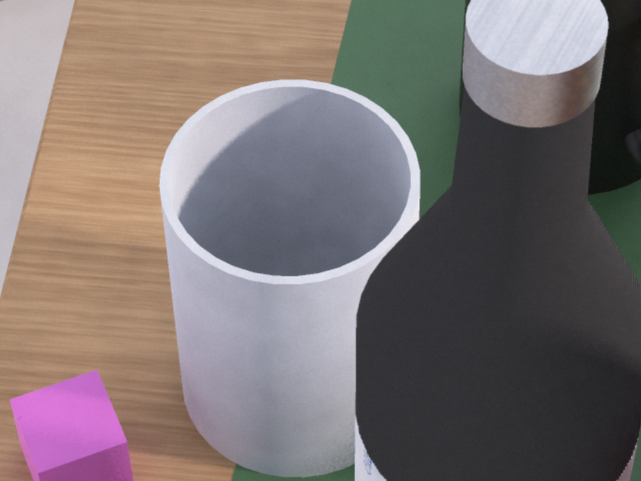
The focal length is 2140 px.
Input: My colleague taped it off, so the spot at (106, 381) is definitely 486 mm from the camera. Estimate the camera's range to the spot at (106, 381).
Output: 486 mm
